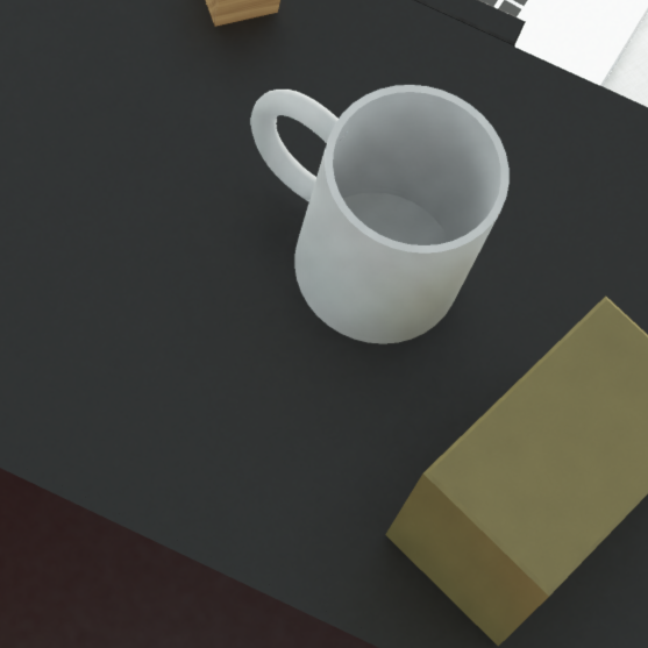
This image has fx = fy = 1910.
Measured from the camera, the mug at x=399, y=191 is 80 centimeters away.
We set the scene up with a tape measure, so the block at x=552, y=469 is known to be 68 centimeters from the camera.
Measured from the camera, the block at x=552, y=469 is 68 centimeters away.
